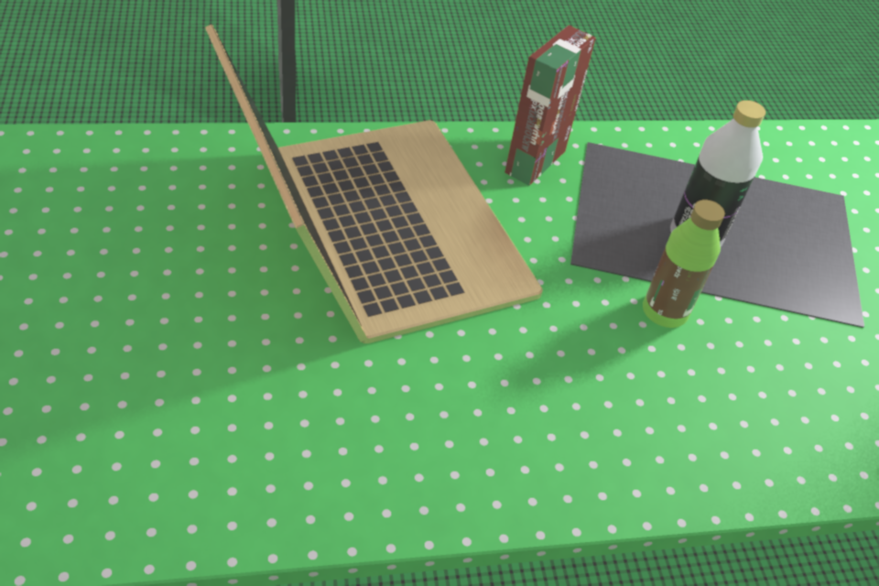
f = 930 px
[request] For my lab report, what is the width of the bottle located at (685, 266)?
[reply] 51 mm.
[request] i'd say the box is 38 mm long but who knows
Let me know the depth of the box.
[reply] 1056 mm.
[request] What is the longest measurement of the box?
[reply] 191 mm.
